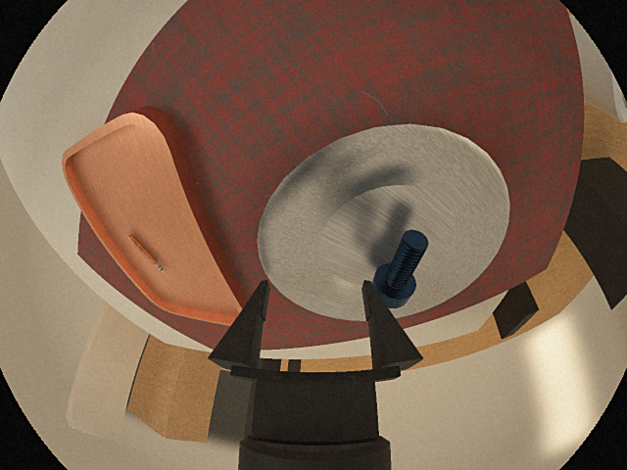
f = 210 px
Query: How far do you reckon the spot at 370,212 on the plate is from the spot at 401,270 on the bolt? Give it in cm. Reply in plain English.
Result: It's about 3.9 cm.
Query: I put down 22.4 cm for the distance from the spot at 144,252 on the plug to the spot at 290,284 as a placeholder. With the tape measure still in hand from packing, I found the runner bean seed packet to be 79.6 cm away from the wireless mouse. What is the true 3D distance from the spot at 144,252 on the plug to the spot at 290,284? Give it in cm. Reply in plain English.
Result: Roughly 14.1 cm.
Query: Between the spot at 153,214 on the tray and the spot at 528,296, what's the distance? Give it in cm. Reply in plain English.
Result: Just about 224.4 cm.
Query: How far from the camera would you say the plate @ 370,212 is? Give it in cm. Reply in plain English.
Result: The depth is 11.6 cm.
